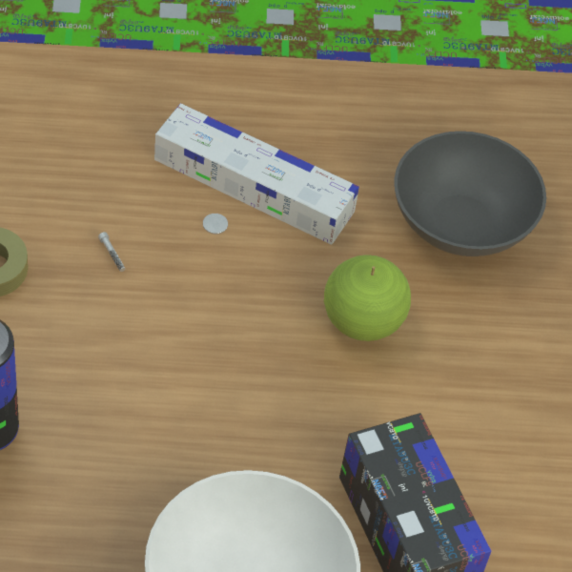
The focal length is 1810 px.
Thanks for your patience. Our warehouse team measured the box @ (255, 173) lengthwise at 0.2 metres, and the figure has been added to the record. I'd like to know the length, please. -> 0.2 metres.
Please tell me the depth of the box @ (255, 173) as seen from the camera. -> Approx. 1.7 metres.
